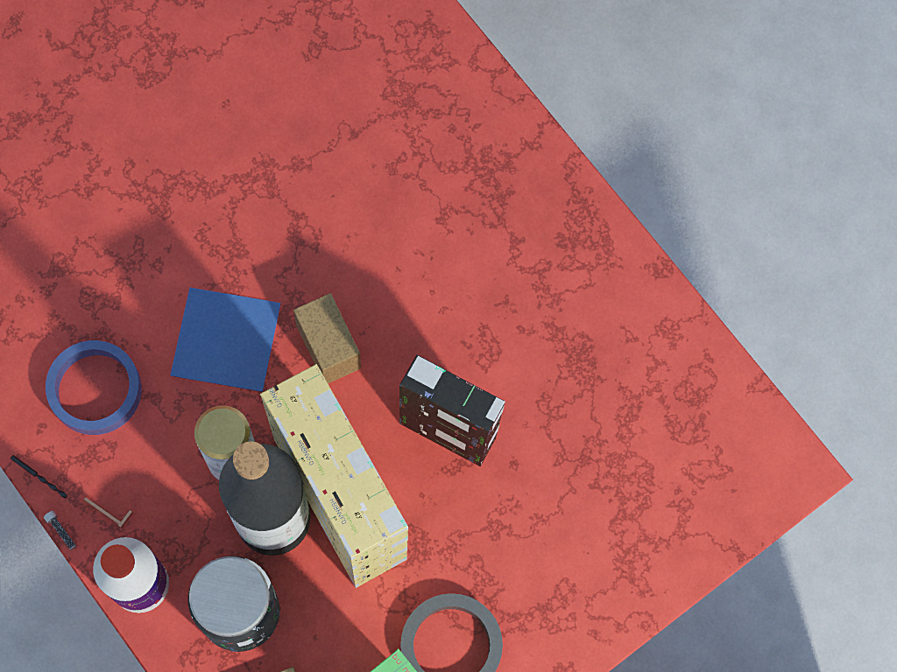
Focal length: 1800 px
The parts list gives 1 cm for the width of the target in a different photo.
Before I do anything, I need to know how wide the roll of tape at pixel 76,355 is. 10 cm
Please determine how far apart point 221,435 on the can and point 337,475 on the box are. 14 cm
